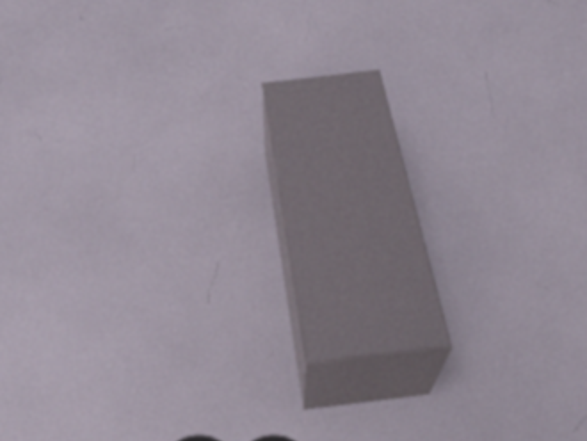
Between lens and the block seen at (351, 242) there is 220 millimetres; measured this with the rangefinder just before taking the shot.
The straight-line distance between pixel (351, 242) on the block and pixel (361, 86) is 55 millimetres.
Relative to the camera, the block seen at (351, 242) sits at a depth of 220 millimetres.
